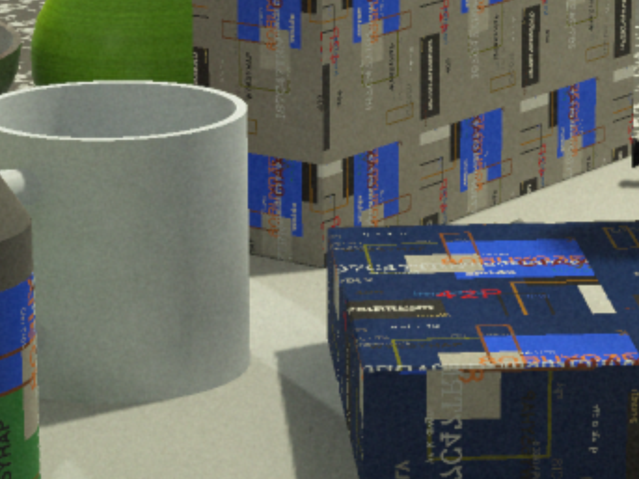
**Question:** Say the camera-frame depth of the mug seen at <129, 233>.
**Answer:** ~84.4 centimetres

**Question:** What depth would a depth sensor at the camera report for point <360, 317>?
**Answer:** ~81.2 centimetres

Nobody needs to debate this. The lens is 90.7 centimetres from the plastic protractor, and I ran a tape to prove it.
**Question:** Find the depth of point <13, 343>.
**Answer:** ~71.5 centimetres

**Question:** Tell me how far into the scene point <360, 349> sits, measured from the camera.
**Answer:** ~78.5 centimetres

